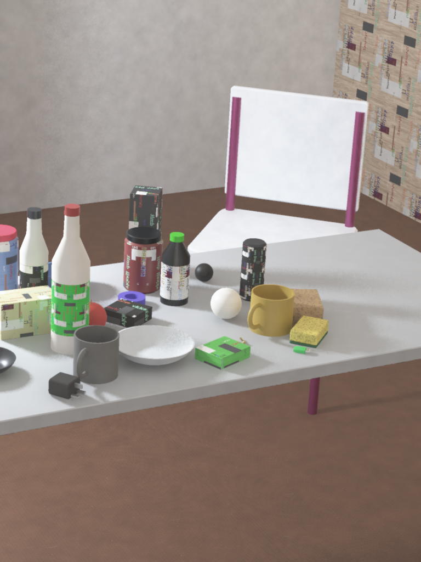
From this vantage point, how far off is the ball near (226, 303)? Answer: It's about 302 cm away.
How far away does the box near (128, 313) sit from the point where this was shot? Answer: About 299 cm.
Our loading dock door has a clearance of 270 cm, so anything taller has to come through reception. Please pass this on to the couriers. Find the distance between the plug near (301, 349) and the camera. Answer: It's 291 cm away.
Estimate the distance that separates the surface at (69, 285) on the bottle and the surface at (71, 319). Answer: Estimated: 7 cm.
